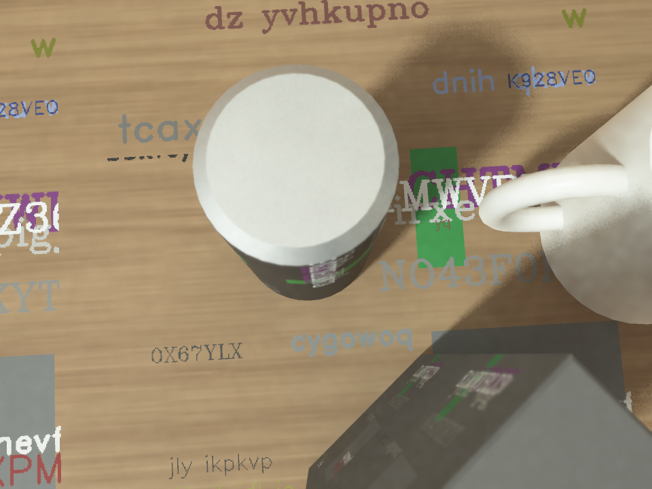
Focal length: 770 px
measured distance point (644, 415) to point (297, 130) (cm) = 20.9
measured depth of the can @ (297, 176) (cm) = 19.2
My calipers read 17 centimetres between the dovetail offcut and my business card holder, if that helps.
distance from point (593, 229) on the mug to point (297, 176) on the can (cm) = 12.4
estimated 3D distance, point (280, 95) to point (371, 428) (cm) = 11.7
